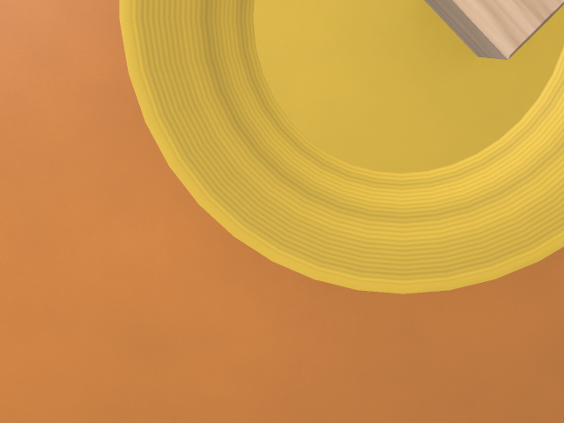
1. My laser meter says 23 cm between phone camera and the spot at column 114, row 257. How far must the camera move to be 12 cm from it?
11 cm.
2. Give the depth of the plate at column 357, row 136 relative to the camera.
21 cm.
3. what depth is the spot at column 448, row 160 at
21.3 cm.
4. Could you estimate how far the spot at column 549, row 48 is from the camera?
20 cm.
